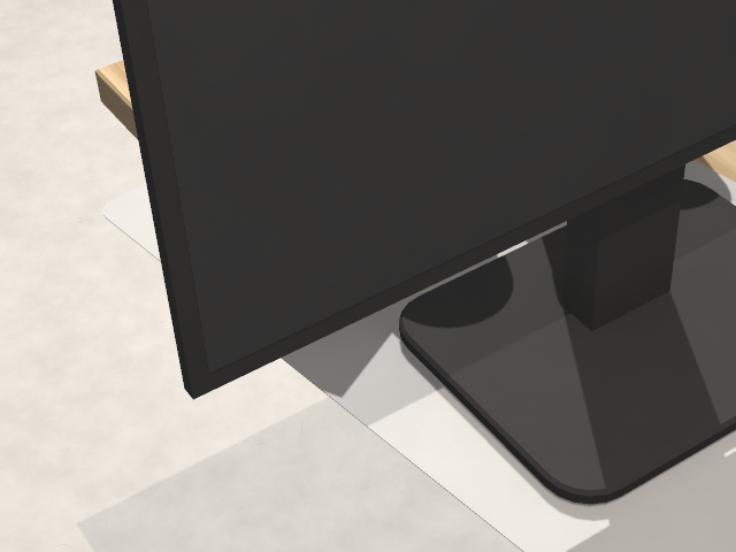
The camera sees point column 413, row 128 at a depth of 59.3 centimetres.
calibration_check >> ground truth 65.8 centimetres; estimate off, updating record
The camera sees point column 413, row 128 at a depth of 65.8 centimetres.
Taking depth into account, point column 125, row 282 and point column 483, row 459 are 175.7 centimetres apart.
